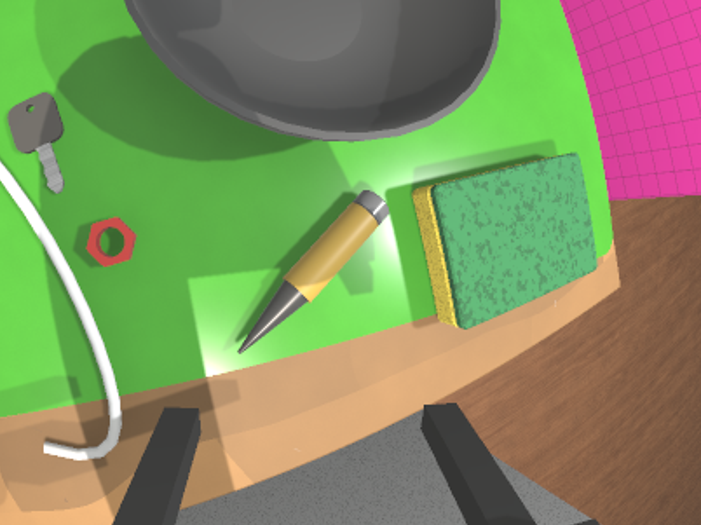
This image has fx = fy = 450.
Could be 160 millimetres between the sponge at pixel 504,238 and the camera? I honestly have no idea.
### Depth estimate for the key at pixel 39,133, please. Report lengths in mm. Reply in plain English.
The distance between the lens and the key at pixel 39,133 is 159 millimetres.

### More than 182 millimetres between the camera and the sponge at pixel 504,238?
Yes

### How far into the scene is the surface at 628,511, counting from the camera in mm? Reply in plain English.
Along the camera's viewing axis, the surface at 628,511 is 1434 millimetres out.

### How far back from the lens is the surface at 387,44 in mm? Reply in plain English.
Relative to the camera, the surface at 387,44 sits at a depth of 213 millimetres.

